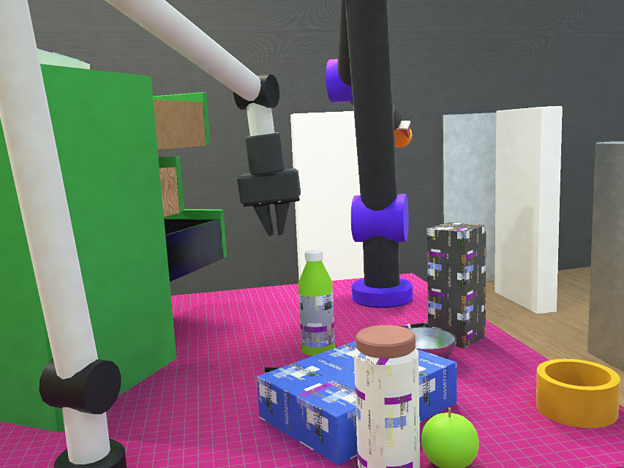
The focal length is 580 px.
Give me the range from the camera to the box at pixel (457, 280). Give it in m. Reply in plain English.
0.943 m.

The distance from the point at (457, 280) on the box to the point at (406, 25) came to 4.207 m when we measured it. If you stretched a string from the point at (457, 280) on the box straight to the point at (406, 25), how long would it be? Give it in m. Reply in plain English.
It comes to 4.207 m.

